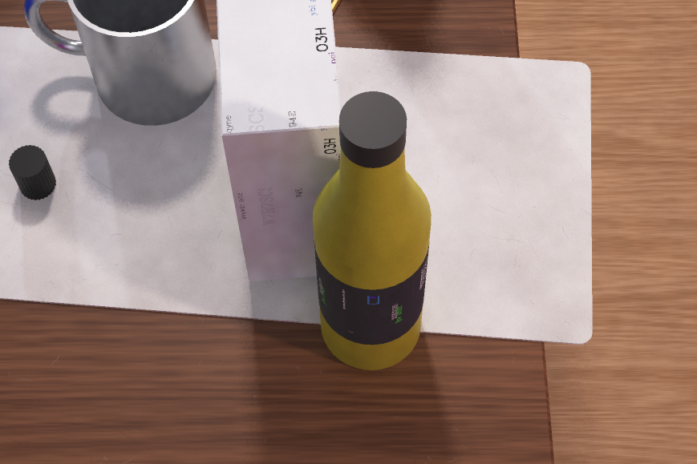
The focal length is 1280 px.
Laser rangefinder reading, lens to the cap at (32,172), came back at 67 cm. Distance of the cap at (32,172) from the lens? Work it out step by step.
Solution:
Depth = 67.0 cm, as given
So the depth is 67.0 cm.
